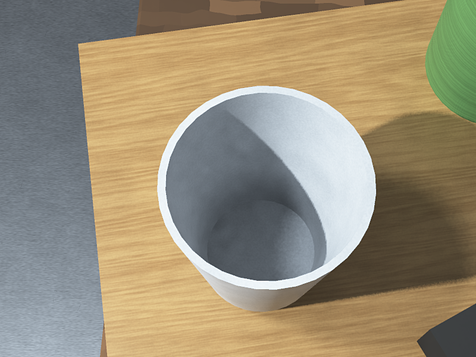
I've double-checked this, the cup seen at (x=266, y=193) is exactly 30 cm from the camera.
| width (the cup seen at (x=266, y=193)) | 6.3 cm |
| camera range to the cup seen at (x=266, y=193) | 30 cm |
